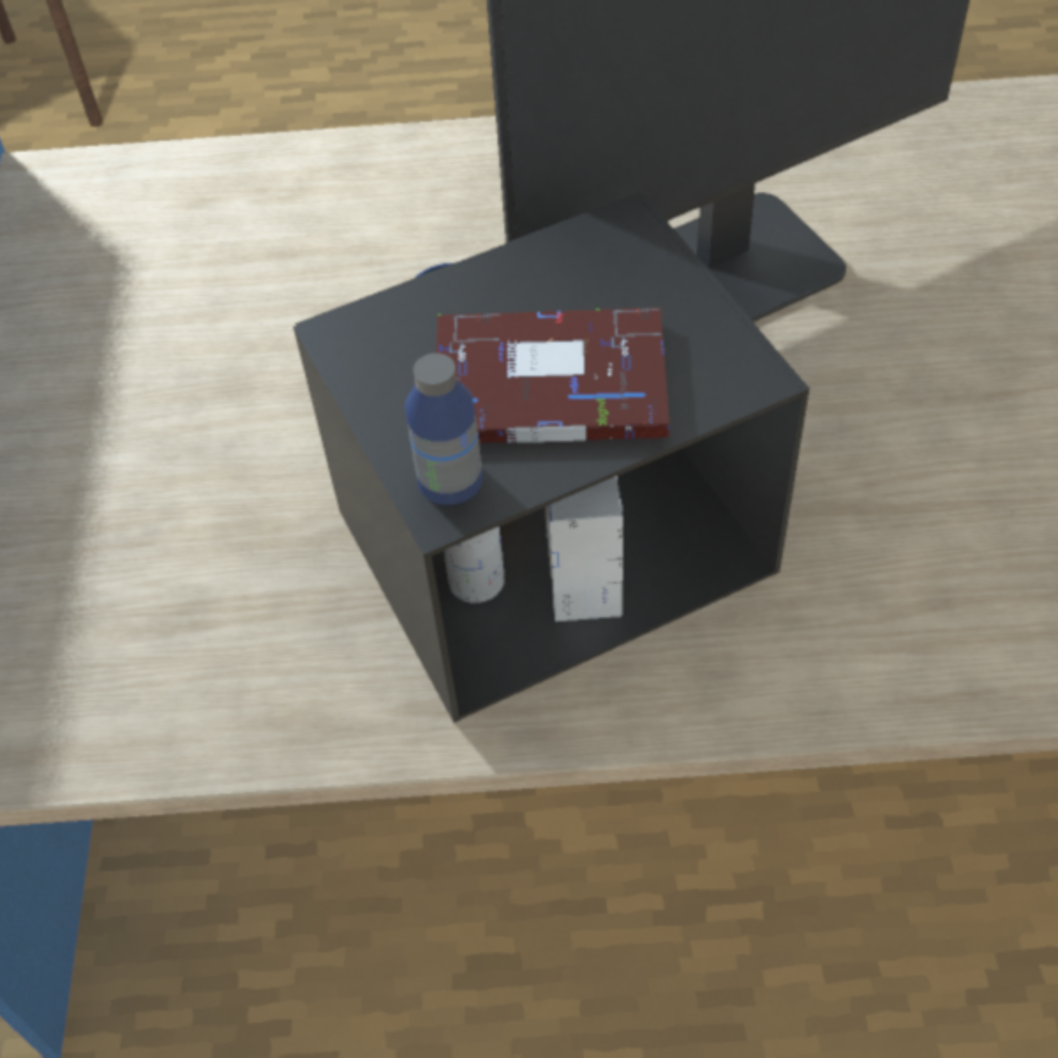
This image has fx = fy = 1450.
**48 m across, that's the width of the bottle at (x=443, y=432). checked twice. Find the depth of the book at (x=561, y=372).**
1187 mm

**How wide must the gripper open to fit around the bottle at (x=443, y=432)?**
Roughly 48 mm. The 48 m figure must have the wrong number or unit.

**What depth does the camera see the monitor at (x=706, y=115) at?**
1444 mm

